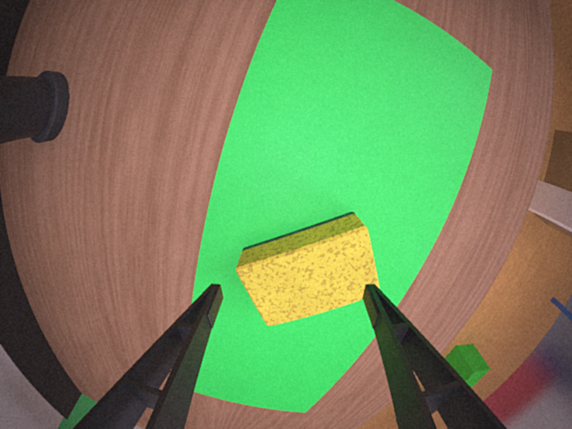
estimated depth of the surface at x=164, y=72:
17 cm.
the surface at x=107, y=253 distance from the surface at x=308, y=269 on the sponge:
24 cm.
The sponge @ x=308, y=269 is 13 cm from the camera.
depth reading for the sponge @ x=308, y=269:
13 cm.
